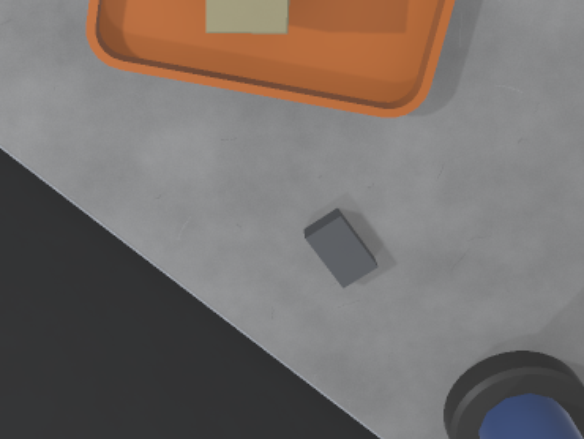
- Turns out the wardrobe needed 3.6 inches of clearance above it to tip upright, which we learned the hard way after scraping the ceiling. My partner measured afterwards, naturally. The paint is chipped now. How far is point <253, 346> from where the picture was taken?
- I'd estimate 53.1 inches.
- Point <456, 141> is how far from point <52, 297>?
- About 27.2 inches.
